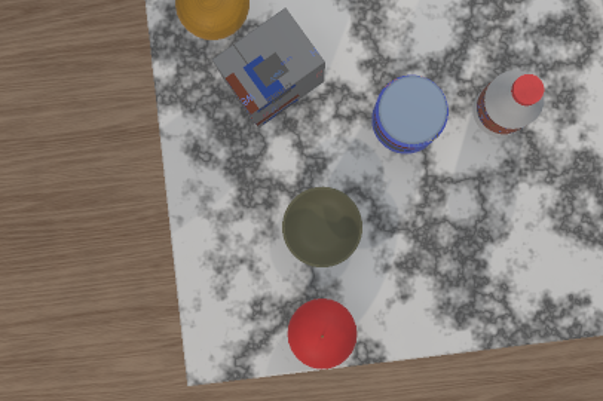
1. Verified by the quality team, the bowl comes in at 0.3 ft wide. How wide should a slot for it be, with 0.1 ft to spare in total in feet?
It works out to 0.4 ft.
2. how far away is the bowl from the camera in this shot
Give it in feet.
The depth is 5.4 ft.
